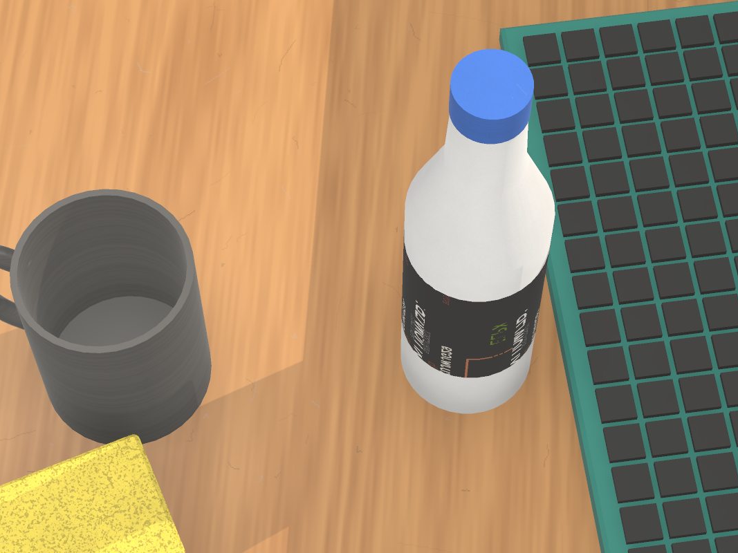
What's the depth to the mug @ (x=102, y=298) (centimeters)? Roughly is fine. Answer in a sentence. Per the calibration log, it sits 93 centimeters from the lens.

The distance between the lens and the mug @ (x=102, y=298) is 93 centimeters.

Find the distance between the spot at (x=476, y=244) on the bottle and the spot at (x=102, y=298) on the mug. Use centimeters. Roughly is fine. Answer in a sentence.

In the real scene, the spot at (x=476, y=244) on the bottle and the spot at (x=102, y=298) on the mug are separated by 23 centimeters, point to point.

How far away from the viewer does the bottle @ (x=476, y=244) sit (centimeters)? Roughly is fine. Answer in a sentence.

The z-distance from the camera to the bottle @ (x=476, y=244) is 78 centimeters.

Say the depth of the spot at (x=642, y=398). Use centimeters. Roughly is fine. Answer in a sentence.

The camera is separated from the spot at (x=642, y=398) by 90 centimeters.

